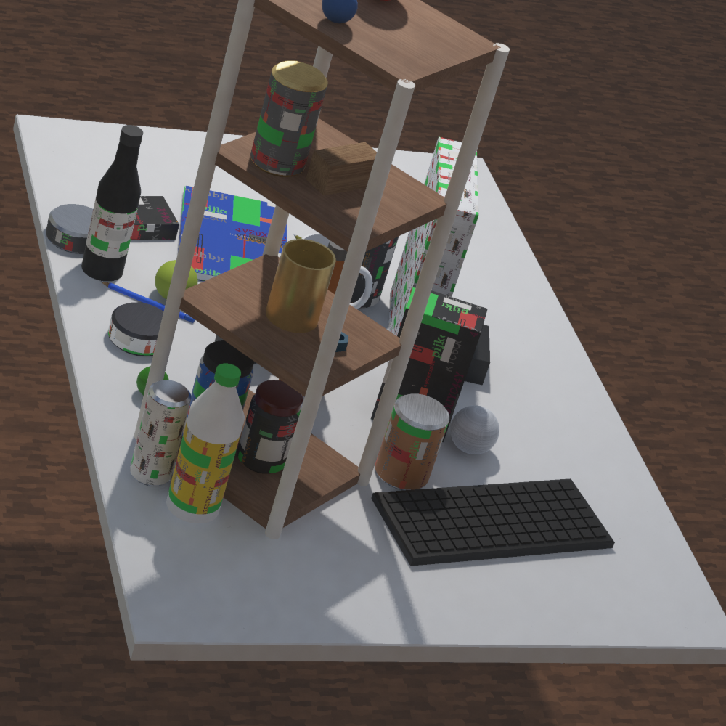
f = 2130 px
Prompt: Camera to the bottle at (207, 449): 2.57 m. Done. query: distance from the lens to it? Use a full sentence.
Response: The distance between the lens and the bottle at (207, 449) is 2.57 m.

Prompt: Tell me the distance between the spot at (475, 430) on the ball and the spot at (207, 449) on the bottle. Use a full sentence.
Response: As the crow flies, the spot at (475, 430) on the ball to the spot at (207, 449) on the bottle is 0.44 m.

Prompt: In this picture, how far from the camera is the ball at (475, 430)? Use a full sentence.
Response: The range from the camera to the ball at (475, 430) is 2.86 m.

